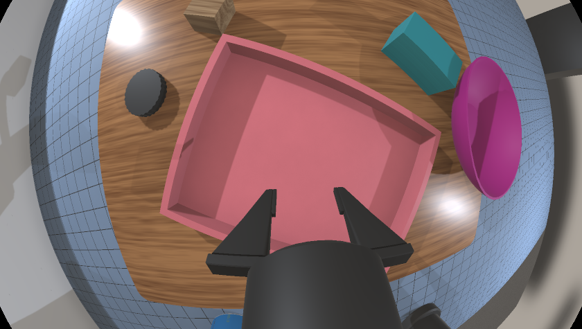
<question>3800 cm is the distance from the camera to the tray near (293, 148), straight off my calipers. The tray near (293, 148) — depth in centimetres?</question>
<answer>Roughly 18.8 cm. The 3800 cm figure must have the wrong number or unit.</answer>
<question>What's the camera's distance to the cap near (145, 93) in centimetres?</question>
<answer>16 cm.</answer>
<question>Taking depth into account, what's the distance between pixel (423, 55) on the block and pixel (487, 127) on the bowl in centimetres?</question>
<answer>19.6 cm.</answer>
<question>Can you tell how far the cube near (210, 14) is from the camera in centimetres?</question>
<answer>13.8 cm.</answer>
